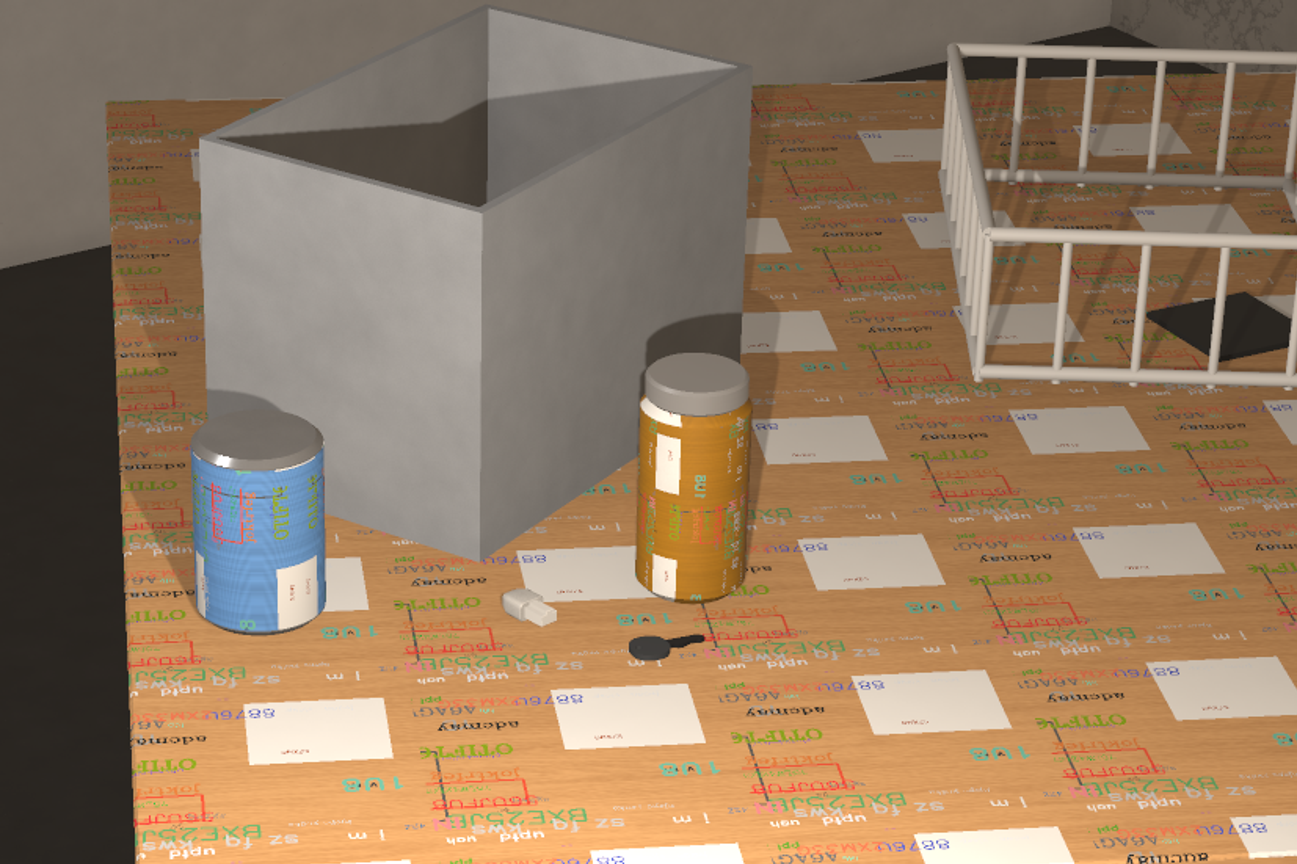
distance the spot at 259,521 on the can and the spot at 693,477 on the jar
From the spot at 259,521 on the can to the spot at 693,477 on the jar it is 0.25 meters.

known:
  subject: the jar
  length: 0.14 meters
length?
Along its longest axis, the jar measures 0.14 meters.

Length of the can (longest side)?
Along its longest axis, the can measures 0.12 meters.

